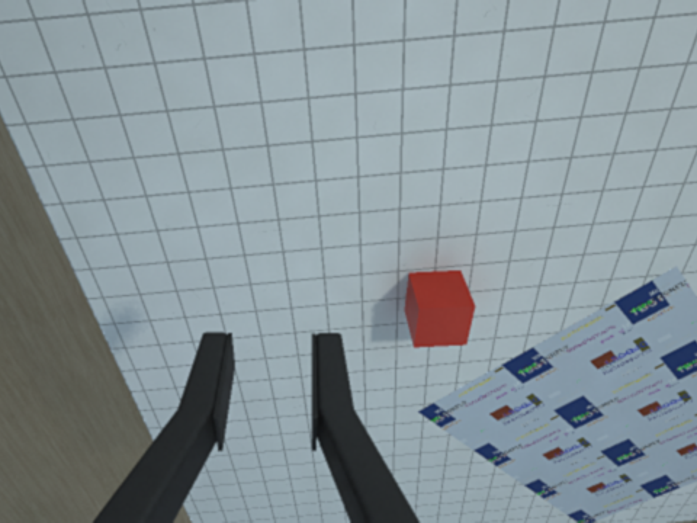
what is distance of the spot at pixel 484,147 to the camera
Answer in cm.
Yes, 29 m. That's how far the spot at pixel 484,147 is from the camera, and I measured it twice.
That 29 m doesn't fit this picture. I'd estimate 29 cm.
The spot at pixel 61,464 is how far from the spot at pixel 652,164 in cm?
About 211.1 cm
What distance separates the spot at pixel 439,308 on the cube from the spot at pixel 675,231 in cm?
About 15.7 cm
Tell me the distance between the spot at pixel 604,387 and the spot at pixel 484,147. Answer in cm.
About 25.1 cm
